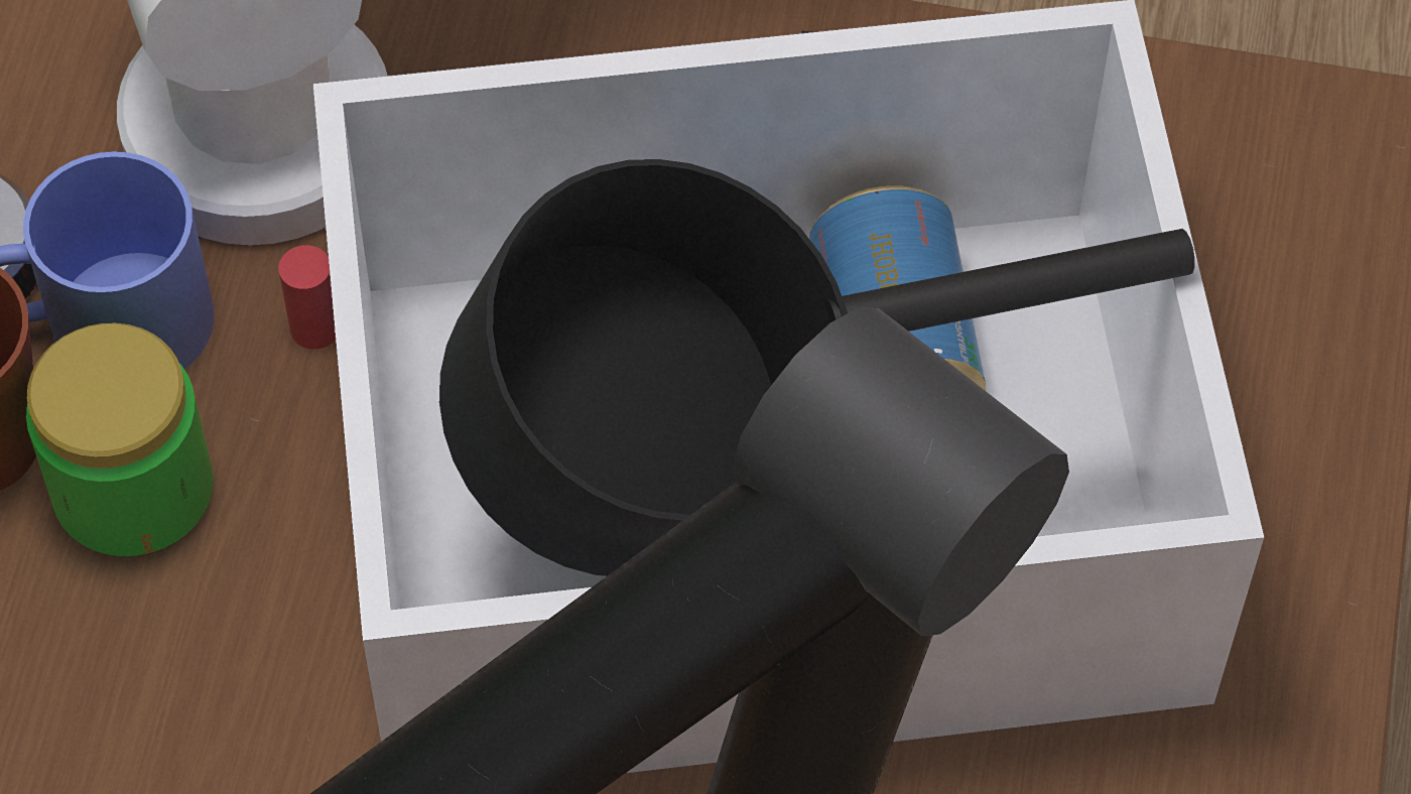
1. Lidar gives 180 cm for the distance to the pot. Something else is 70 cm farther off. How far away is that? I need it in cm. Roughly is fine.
Going by the figure you gave, it's 250 cm.
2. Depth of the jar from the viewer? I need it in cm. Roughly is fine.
It's 181 cm away.
